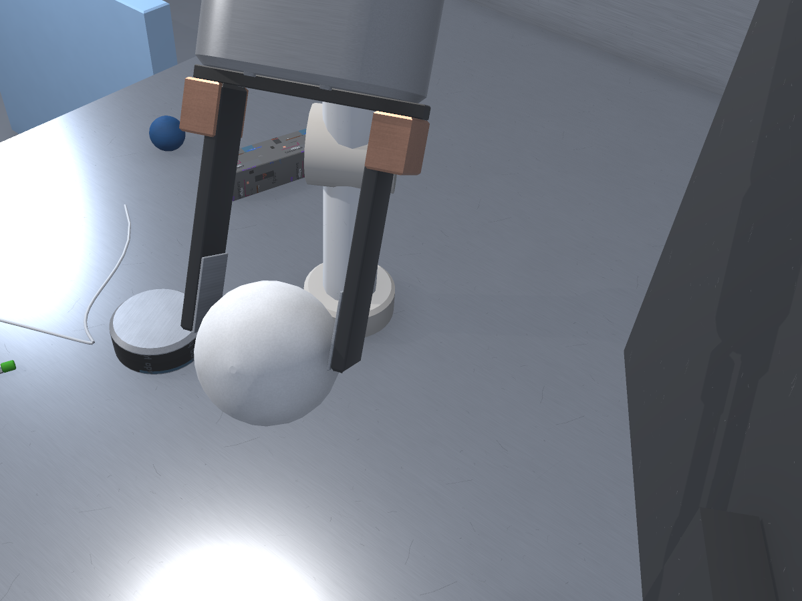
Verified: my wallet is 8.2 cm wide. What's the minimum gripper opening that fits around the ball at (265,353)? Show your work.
Depth: about 34.9 cm
Opposite edges: (194, 359), (329, 348)
Apparent size = sqrt((329 - 194)^2 + (359 - 348)^2) = 135 px
Focal length: about 800 px
True size = depth * apparent size / focal length = 34.9 * 135 / 800 = 5.9 cm
